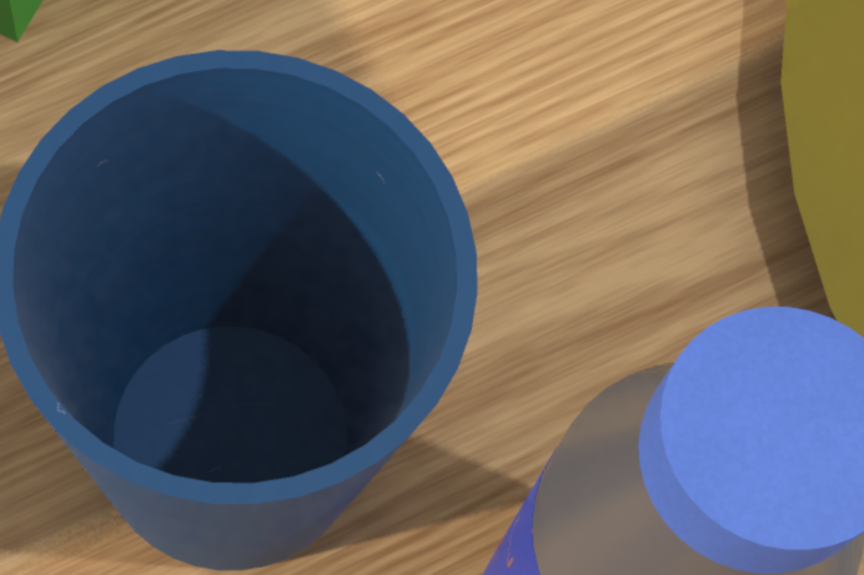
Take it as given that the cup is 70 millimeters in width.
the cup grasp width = 70 millimeters
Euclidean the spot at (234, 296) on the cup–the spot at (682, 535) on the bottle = 140 millimeters
